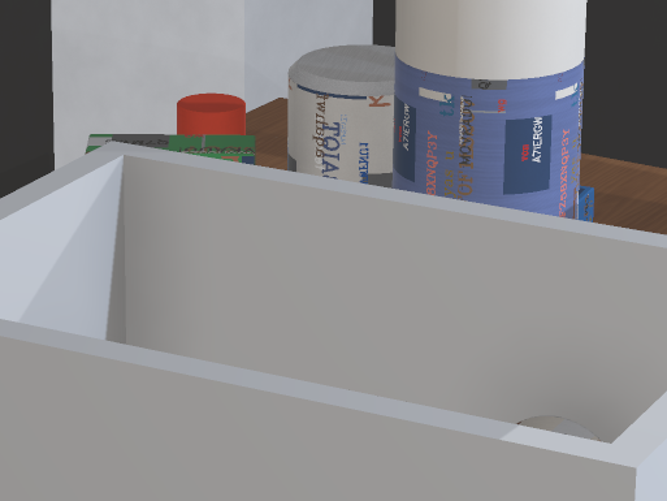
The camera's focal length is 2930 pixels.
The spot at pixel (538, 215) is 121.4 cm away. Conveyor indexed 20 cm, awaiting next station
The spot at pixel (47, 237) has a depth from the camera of 123.7 cm.
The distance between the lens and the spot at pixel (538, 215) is 121.4 cm.
